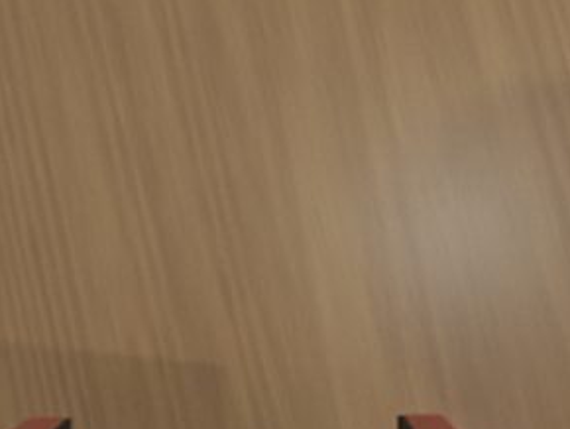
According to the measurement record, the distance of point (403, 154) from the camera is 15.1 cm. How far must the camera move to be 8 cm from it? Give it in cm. 7.1 cm.
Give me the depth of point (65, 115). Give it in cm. 15.1 cm.
